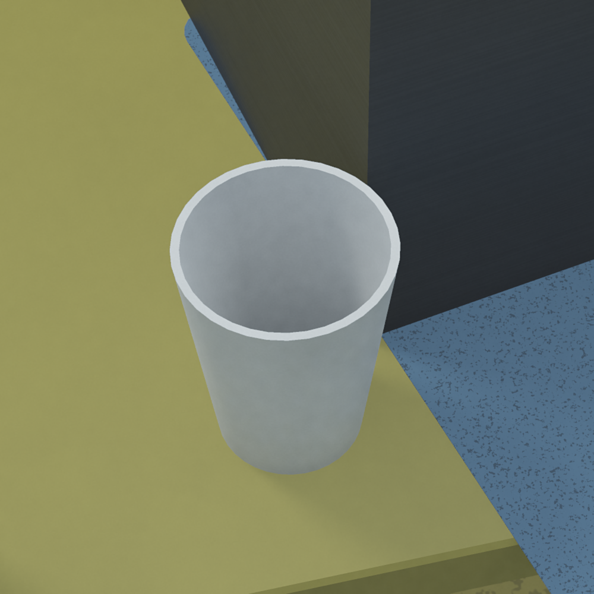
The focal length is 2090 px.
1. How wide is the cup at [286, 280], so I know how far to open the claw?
72 millimeters.
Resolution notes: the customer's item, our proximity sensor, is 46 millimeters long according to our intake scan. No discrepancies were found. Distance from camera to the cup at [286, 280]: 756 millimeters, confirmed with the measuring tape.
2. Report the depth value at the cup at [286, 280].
756 millimeters.
